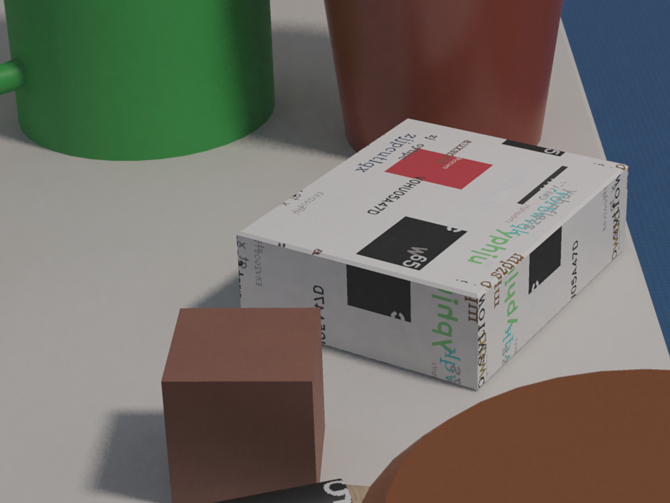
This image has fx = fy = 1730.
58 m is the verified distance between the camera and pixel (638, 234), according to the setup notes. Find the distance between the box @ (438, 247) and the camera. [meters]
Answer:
That's 0.437 m.
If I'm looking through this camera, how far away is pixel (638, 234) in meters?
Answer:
That 58 m doesn't fit this picture. I'd estimate 2.379 m.
